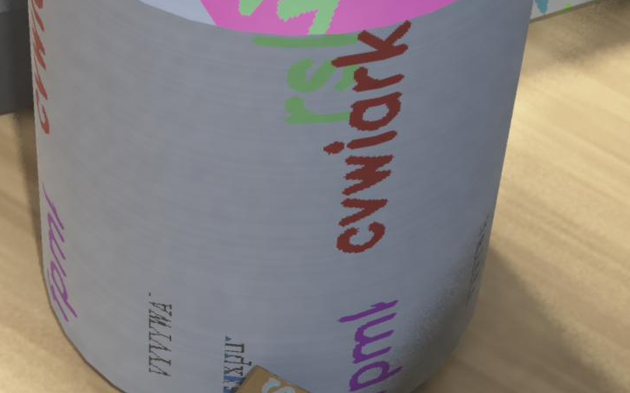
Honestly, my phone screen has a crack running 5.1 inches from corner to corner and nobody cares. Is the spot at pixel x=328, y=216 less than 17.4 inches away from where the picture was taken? yes
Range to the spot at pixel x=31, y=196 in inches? 16.6
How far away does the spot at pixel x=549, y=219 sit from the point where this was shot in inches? 16.7
